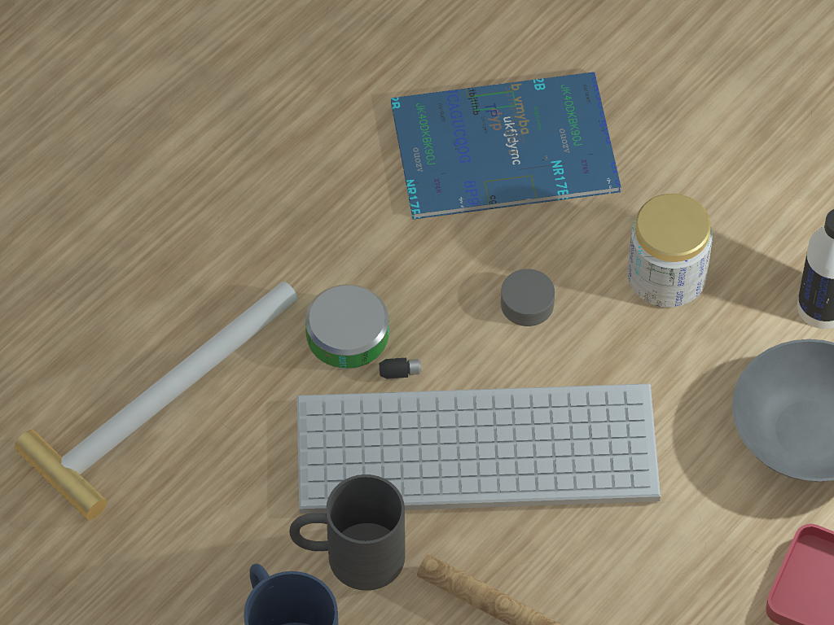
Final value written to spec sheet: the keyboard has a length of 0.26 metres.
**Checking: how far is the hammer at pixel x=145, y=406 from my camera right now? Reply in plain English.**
2.31 metres from the camera.

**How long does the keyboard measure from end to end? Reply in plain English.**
0.26 metres.

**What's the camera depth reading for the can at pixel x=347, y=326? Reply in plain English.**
The depth is 2.33 metres.

